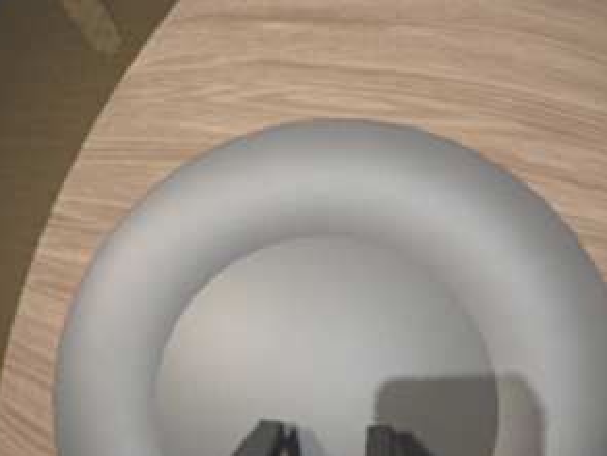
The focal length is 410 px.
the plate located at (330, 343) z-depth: 0.12m
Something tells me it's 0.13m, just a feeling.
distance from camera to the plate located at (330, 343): 0.12m
